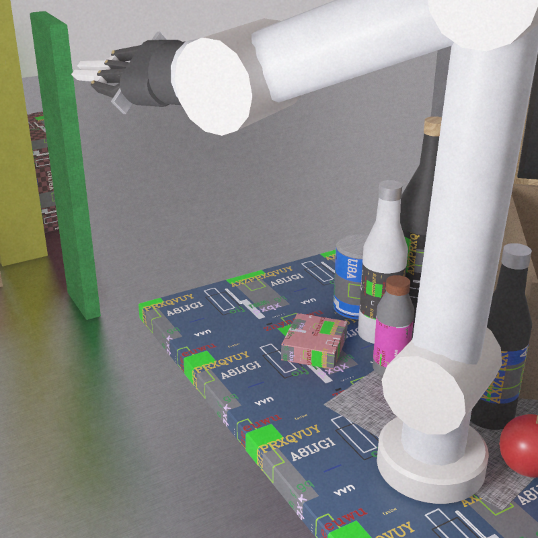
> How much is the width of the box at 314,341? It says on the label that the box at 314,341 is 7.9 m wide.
It looks closer to 7.9 centimetres, so I'd double-check that 7.9 m.
